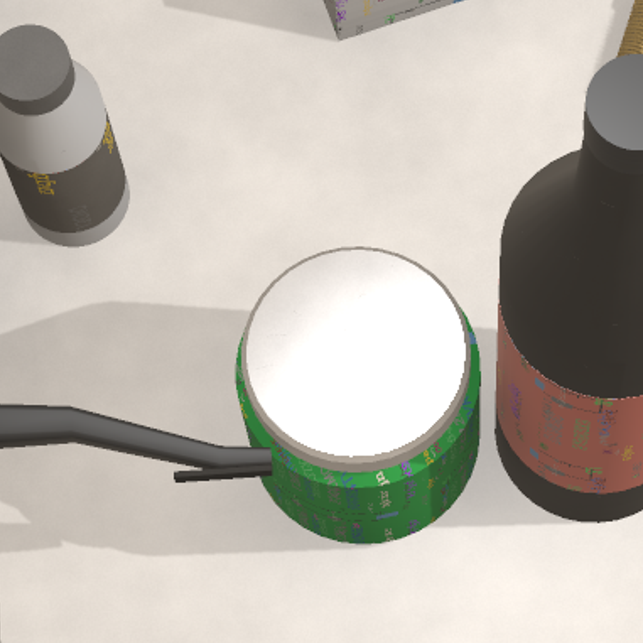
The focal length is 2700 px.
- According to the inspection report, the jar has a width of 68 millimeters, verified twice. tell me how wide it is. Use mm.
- 68 millimeters wide.
